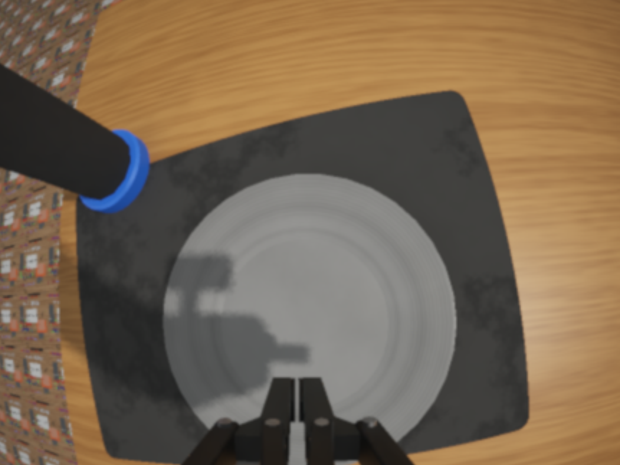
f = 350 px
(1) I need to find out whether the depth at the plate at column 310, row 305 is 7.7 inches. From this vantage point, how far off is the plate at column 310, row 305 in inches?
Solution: 10.8 inches
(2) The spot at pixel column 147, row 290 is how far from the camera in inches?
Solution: 12.1 inches
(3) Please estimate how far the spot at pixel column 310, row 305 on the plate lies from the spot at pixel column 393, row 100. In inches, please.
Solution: 7.7 inches
